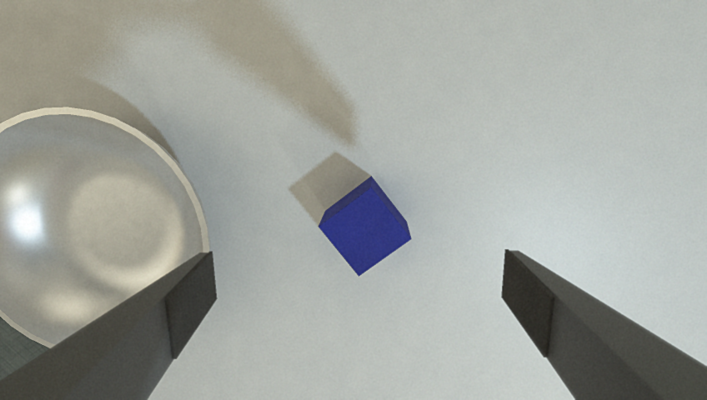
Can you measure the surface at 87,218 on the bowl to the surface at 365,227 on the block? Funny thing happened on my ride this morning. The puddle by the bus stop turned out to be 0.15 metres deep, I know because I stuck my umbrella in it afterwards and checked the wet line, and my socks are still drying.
0.155 metres
